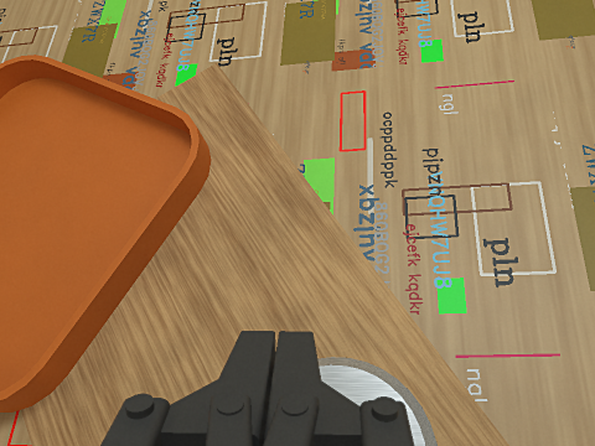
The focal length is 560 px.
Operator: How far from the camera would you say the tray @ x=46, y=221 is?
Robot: 0.404 m.
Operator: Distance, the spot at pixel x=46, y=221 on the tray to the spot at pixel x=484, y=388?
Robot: 0.311 m.
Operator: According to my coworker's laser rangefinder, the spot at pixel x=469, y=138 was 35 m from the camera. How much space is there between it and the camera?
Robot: Roughly 0.368 m. The 35 m figure must have the wrong number or unit.
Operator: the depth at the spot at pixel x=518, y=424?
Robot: 0.282 m.
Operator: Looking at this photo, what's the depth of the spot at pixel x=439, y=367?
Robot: 0.303 m.
